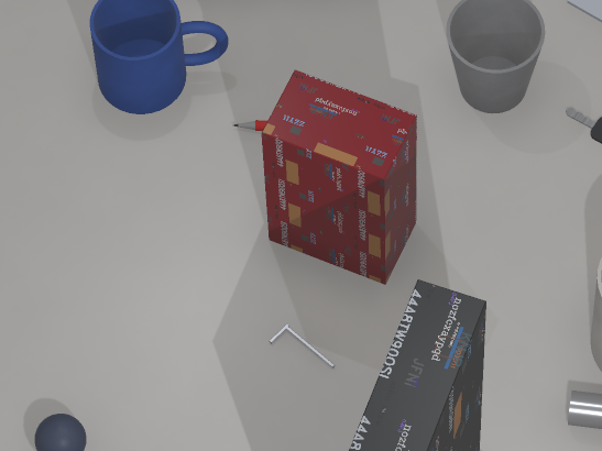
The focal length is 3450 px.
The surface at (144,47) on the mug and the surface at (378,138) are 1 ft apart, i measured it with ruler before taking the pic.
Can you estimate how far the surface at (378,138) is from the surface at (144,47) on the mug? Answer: 1 ft.
